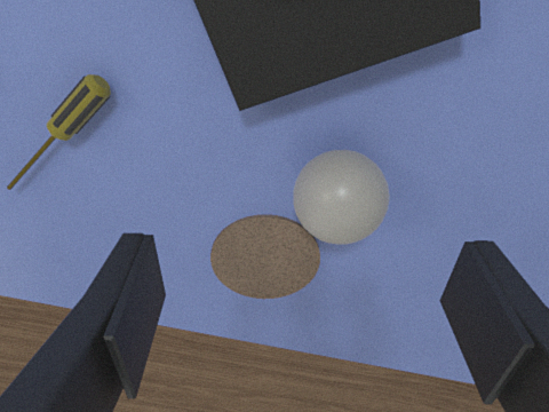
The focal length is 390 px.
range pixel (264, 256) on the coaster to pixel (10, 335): 159.8 cm
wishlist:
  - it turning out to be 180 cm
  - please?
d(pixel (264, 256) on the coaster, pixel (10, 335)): 159.8 cm
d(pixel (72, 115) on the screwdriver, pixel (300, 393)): 176 cm
